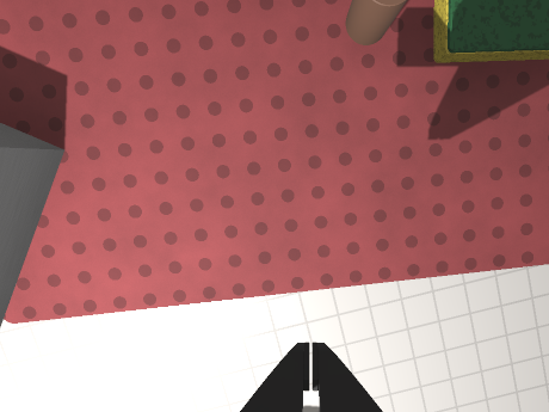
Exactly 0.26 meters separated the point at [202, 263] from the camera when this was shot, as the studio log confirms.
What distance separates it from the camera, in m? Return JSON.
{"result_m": 0.26}
